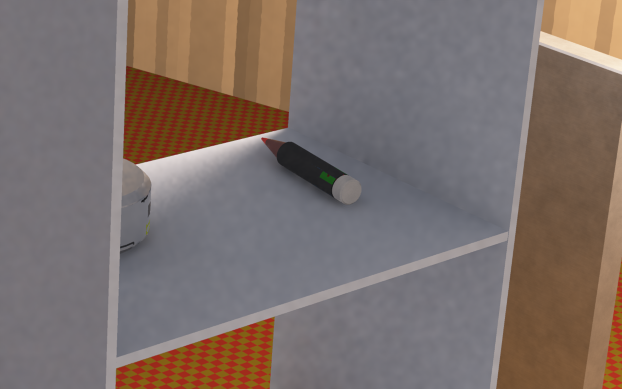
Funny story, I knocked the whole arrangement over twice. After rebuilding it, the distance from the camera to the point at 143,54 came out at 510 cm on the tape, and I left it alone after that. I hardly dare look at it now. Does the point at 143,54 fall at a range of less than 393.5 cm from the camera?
Nope

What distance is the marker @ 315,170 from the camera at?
111 cm

